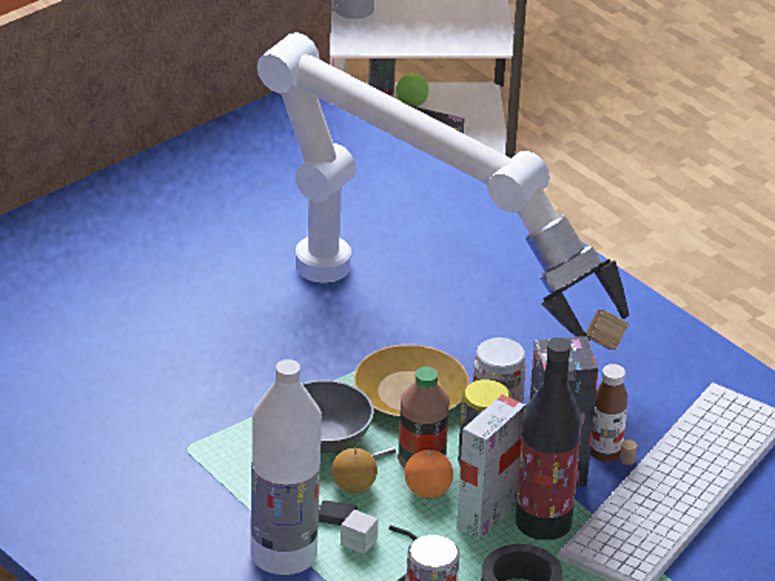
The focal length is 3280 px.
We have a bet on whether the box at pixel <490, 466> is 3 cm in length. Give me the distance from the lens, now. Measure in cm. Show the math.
True span: about 18.6 cm
Edges: (483, 534), (495, 400)
Span in pixels = sqrt((495 - 483)^2 + (534 - 400)^2) = 135 px
Depth = focal length * true span / span in pixels = 3280 * 18.6 / 135 = 451.9 cm
